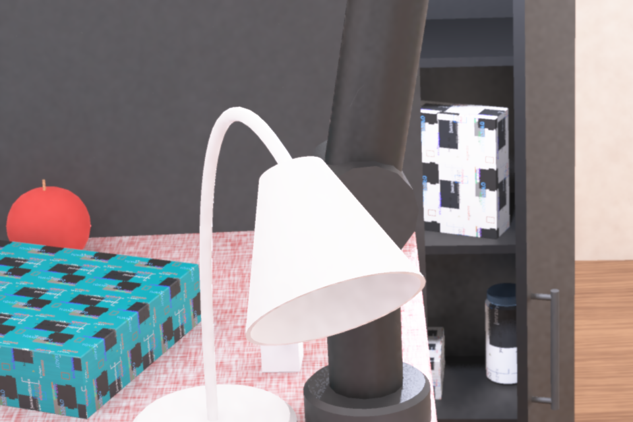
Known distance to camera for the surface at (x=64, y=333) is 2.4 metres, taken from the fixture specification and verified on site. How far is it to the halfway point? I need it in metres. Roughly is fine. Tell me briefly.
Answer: That would be 1.2 metres.
